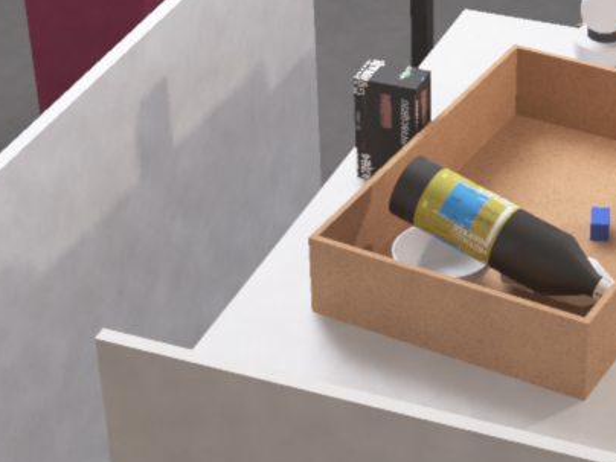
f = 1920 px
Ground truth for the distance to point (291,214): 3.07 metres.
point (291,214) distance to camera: 3.07 metres.
